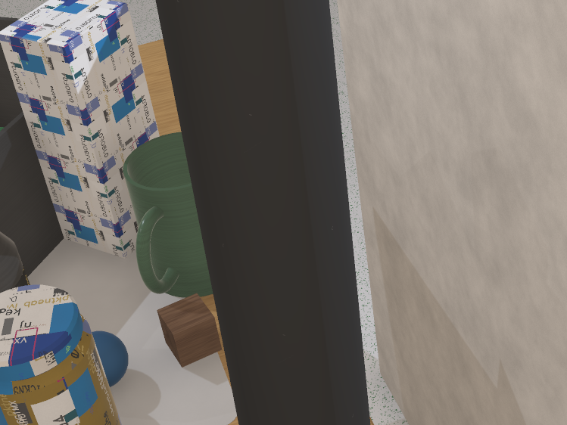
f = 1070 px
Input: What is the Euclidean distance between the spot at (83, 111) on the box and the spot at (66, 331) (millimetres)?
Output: roughly 241 millimeters
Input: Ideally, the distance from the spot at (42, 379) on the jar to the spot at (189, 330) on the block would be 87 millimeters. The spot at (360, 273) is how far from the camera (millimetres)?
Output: roughly 1754 millimeters
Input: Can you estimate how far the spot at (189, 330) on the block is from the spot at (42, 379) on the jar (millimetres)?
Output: roughly 170 millimeters
